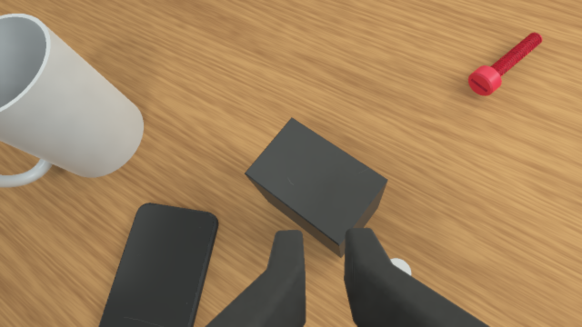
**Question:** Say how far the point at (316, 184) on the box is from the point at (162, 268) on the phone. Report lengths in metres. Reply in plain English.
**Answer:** Close to 0.149 m.

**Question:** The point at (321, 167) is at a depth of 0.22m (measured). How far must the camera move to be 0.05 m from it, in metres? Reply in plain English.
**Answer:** Going by the figure you gave, it's 0.17 m.

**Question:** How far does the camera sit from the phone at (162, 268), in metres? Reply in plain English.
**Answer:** The depth is 0.283 m.

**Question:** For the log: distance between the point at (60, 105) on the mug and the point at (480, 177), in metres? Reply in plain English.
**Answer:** It comes to 0.327 m.

